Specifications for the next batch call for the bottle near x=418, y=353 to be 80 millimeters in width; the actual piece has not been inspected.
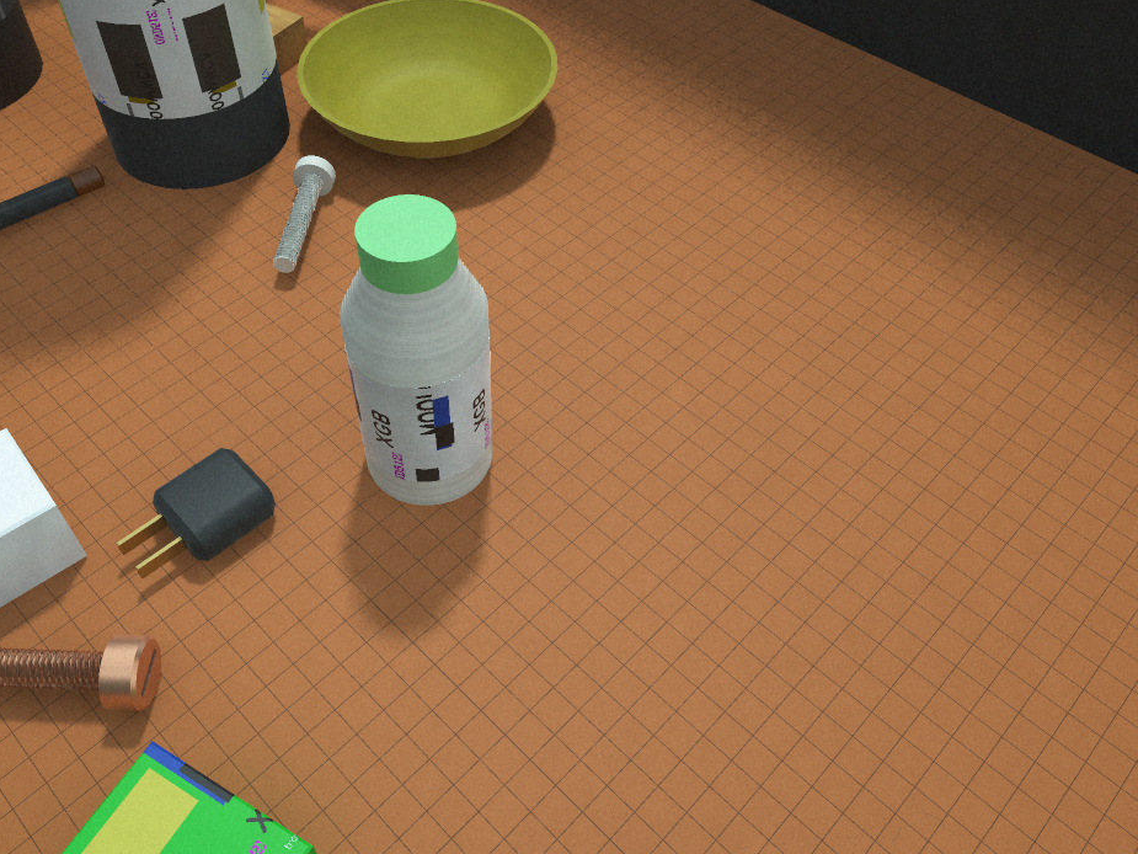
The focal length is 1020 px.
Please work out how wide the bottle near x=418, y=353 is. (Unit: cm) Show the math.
Depth ≈ 32.3 cm
Endpoints: (346, 353), (489, 346)
Size in the image = √((489 − 346)² + (353 − 346)²) = 143 px
Actual size = depth × size in the image / focal length = 32.3 × 143 / 1020 = 4.5 cm
